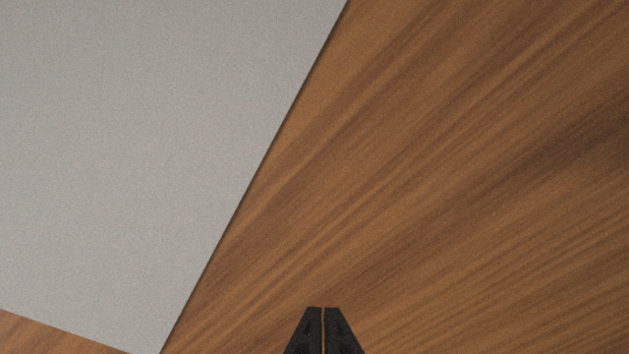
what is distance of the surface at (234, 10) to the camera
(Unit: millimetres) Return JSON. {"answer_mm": 146}
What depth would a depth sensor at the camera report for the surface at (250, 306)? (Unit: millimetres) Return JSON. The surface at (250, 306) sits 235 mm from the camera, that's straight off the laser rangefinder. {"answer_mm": 235}
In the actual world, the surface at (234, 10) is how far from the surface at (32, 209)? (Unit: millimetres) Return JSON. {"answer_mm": 176}
